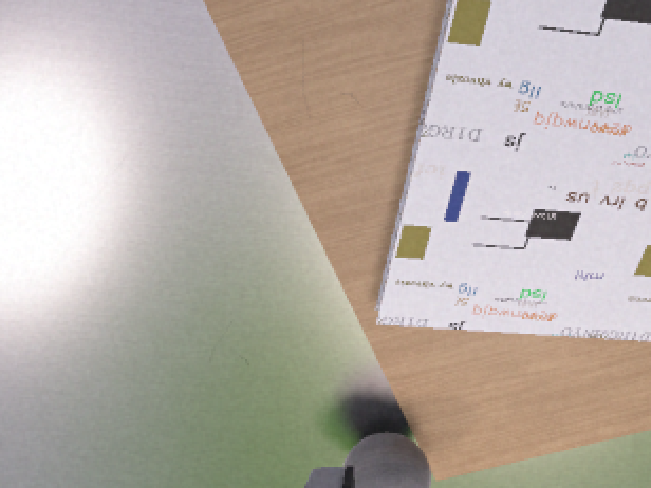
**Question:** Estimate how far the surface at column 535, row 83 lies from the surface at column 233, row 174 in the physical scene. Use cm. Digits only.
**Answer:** 13.5

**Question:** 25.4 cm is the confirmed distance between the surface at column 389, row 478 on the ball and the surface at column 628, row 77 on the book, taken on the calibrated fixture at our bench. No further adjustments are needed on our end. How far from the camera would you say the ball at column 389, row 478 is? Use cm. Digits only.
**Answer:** 59.5

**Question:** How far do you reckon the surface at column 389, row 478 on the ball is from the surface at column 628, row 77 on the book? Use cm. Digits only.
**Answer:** 25.4

